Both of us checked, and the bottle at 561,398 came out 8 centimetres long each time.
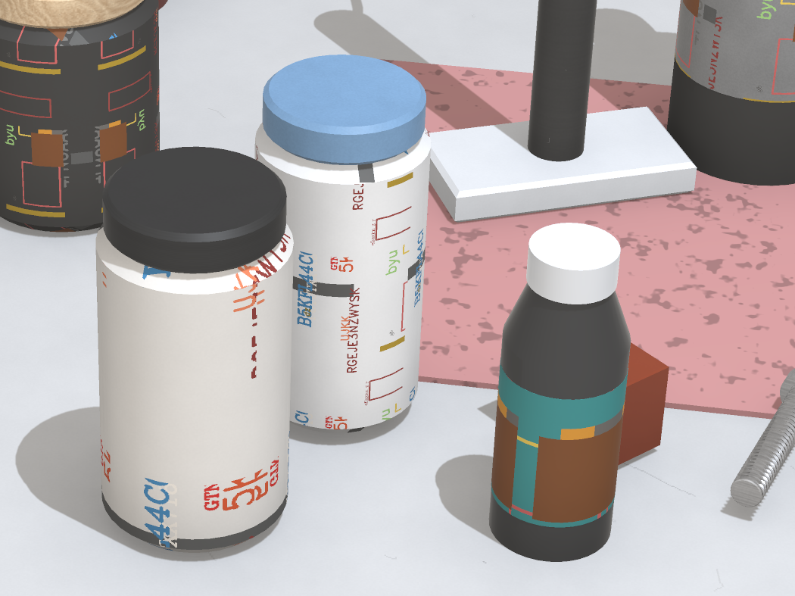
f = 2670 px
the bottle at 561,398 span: 8 centimetres
